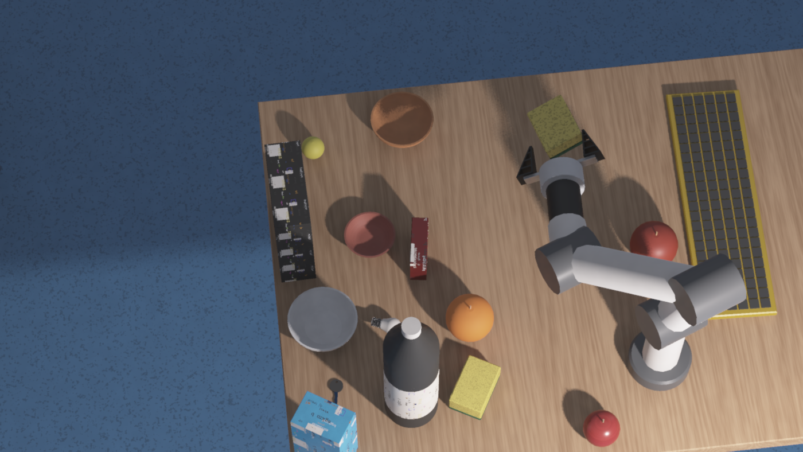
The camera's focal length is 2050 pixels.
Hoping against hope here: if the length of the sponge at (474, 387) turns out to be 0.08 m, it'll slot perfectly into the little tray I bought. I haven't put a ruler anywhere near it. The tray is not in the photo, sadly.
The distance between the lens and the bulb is 3.41 m.
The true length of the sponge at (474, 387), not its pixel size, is 0.09 m.
